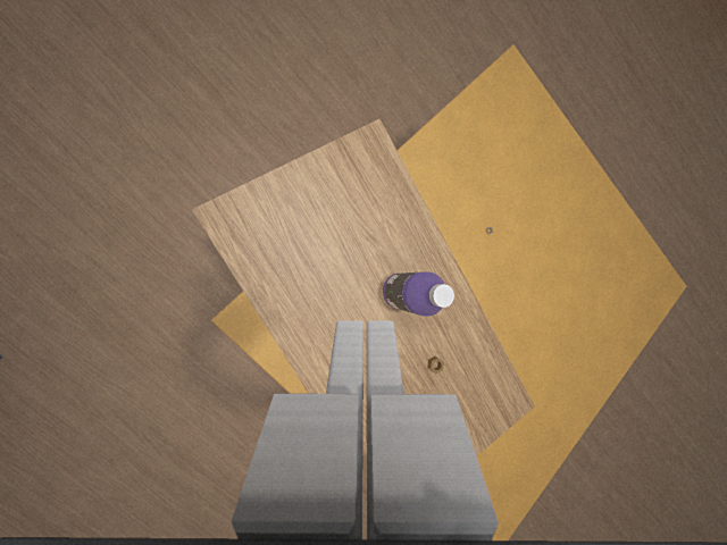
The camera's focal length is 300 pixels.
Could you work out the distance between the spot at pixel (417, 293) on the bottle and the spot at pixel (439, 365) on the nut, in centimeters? 21.4 centimetres.
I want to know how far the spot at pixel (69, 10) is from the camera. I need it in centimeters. 99.8 centimetres.
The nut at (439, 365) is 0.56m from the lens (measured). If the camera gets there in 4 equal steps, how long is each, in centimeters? 14 centimetres.
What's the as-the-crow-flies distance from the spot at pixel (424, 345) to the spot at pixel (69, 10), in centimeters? 155 centimetres.
